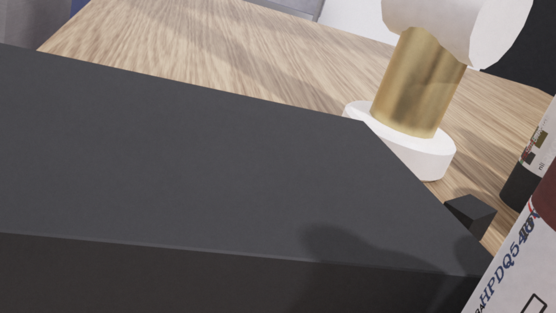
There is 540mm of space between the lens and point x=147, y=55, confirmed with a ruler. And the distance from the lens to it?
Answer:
540mm.
